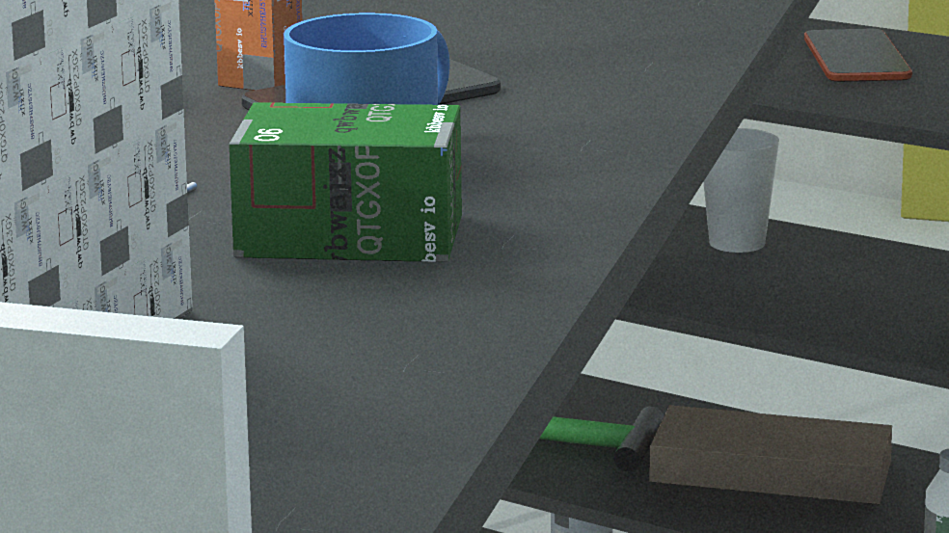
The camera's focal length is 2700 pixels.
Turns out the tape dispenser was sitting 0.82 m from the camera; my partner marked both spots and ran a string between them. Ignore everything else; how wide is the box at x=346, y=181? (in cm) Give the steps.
Depth ~ 142.7 cm
Opposite edges: (230, 180), (461, 183)
Size in pixels = sqrt((461 - 230)**2 + (183 - 180)**2) = 231 px
Real size = depth * size in pixels / focal length = 142.7 * 231 / 2700 = 12.2 cm
